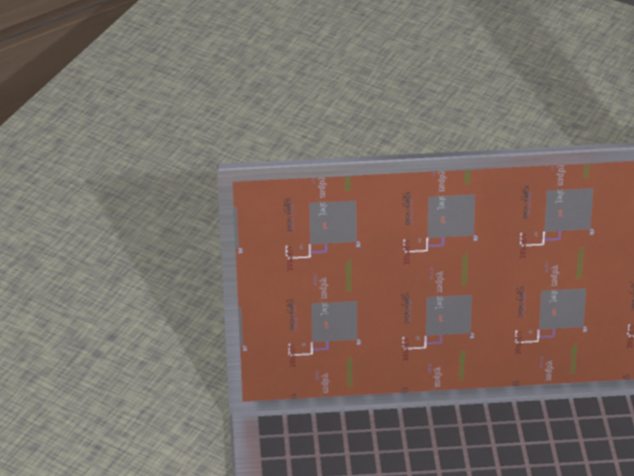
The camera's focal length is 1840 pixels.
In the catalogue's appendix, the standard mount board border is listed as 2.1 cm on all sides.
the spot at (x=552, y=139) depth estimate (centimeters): 144
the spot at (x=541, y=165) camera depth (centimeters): 113.3
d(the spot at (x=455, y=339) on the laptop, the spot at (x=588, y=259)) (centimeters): 10
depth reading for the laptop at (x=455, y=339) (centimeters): 119.5
